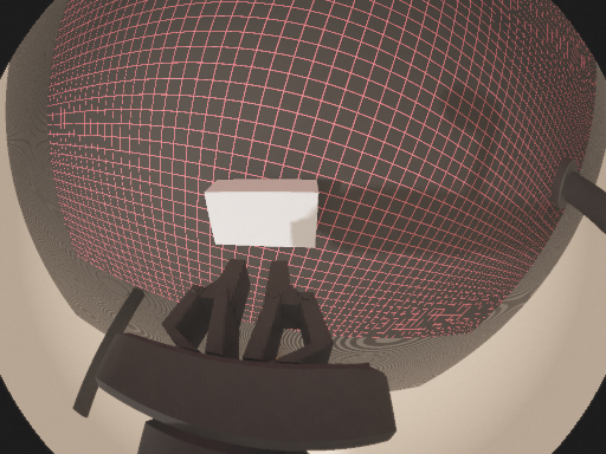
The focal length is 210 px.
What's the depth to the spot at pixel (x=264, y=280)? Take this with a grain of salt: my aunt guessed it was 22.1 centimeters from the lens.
The spot at pixel (x=264, y=280) sits about 23.8 centimeters away.
